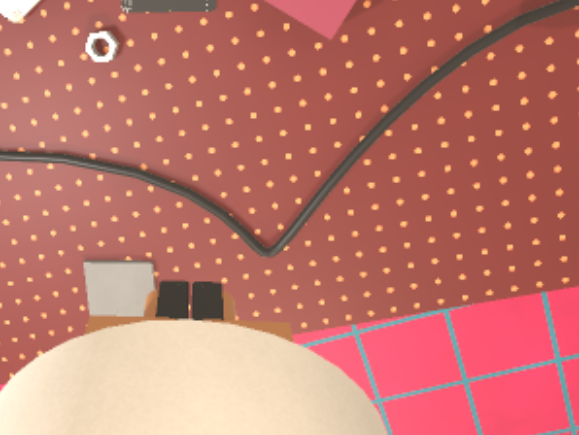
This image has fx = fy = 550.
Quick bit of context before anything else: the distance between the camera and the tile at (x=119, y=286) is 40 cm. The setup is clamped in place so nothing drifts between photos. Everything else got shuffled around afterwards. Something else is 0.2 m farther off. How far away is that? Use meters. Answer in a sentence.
That would be 0.6 m.

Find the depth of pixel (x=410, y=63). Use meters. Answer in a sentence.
Pixel (x=410, y=63) sits 0.359 m from the camera.

